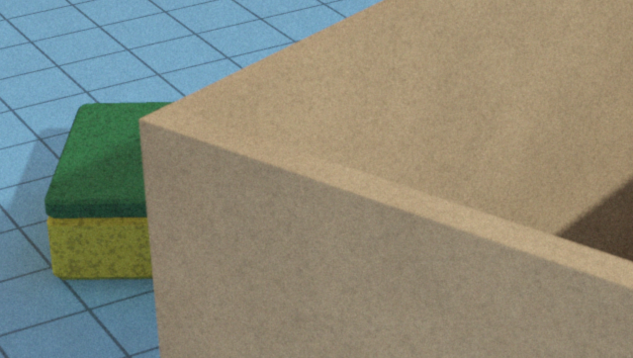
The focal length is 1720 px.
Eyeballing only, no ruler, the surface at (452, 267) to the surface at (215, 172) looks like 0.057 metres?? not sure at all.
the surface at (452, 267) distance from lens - 0.269 metres
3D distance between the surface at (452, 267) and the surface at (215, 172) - 0.05 metres
